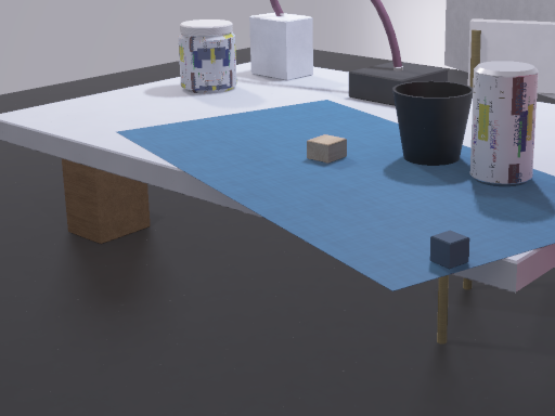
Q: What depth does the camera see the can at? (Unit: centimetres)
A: 96.2 cm
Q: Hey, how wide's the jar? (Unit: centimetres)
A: 8.4 cm
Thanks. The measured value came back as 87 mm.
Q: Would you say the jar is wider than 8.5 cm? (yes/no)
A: yes
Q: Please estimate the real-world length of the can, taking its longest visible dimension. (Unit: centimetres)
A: 13.6 cm
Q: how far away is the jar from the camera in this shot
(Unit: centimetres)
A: 145.4 cm
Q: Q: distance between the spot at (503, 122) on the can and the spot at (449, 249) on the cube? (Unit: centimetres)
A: 24.1 cm
